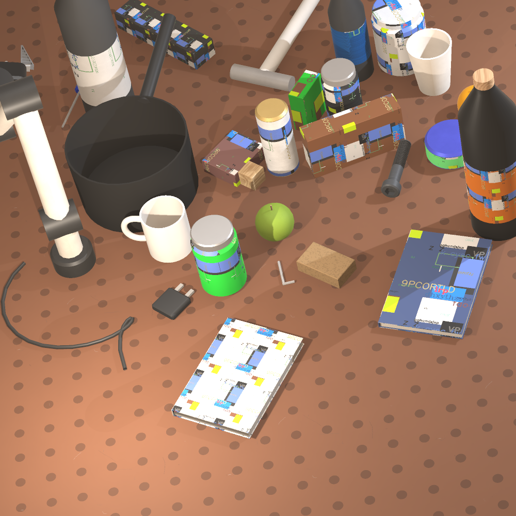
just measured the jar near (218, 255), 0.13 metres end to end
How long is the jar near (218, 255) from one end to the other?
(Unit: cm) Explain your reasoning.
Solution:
Actual size ≈ 13.0 cm (from the question)
There's nothing to calculate: the length is 13.0 cm.
